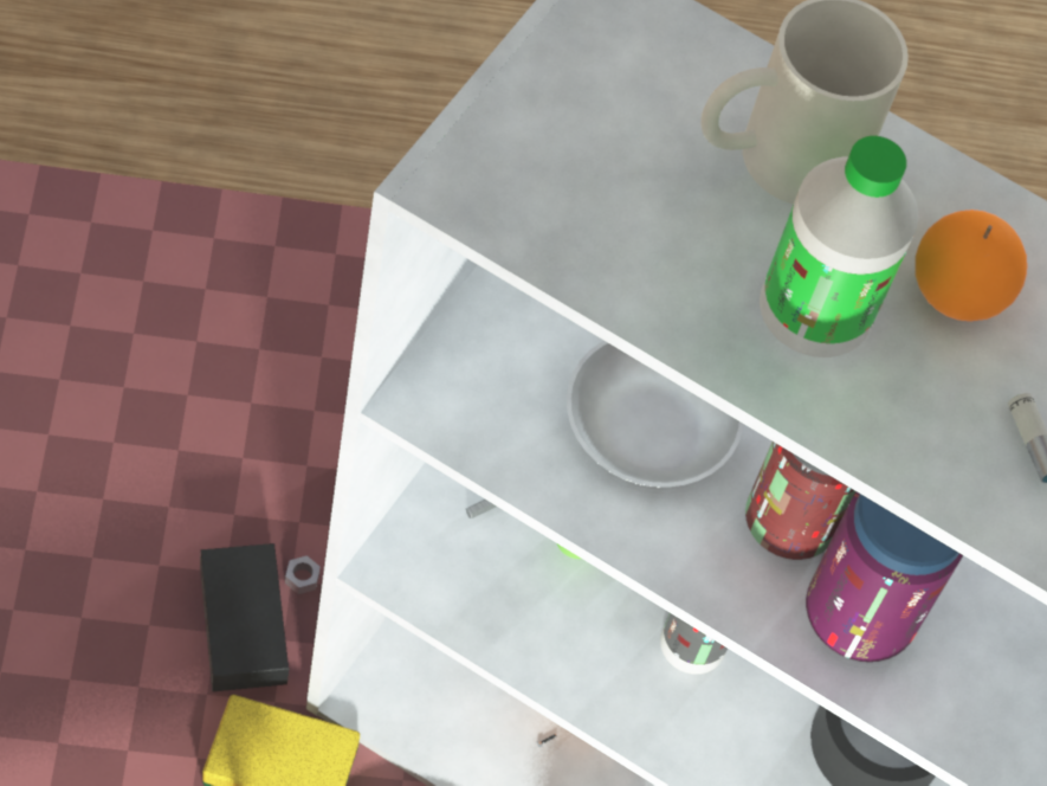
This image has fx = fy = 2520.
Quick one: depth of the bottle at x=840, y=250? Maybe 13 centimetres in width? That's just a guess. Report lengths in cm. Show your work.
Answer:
Physical span ≈ 6.3 cm
Edge pixels: (787, 222), (898, 267)
Span in the image = √((898 − 787)² + (267 − 222)²) = 120 px
Depth = focal length × physical span ÷ span in the image = 2520 × 6.3 ÷ 120 = 132.3 cm
